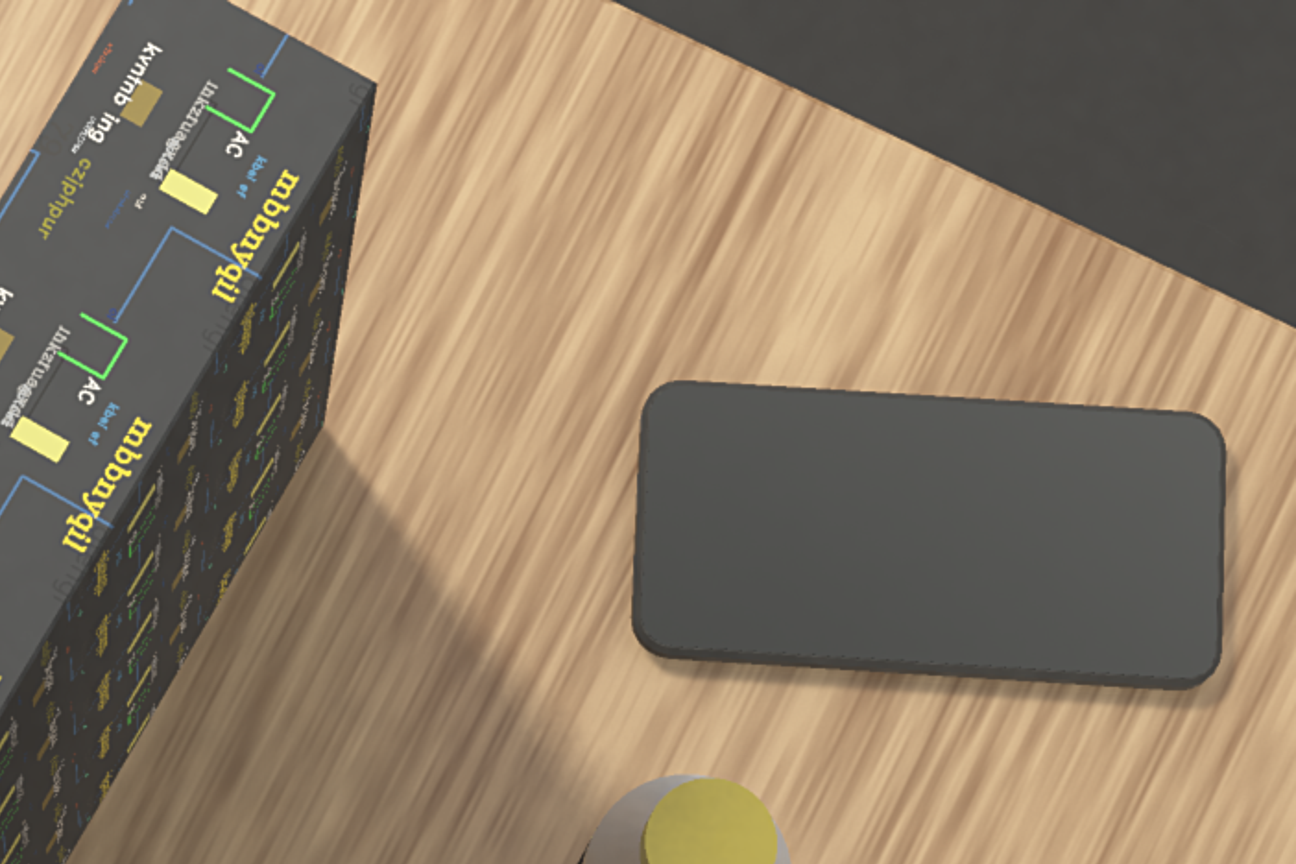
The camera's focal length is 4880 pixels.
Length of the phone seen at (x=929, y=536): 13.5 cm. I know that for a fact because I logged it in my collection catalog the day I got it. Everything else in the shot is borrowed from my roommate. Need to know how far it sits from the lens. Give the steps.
True size ≈ 13.5 cm (from the question)
Opposite edges: (635, 517), (1223, 553)
Size in the image = √((1223 − 635)² + (553 − 517)²) = 589 px
Depth = focal length × true size ÷ size in the image = 4880 × 13.5 ÷ 589 = 111.9 cm
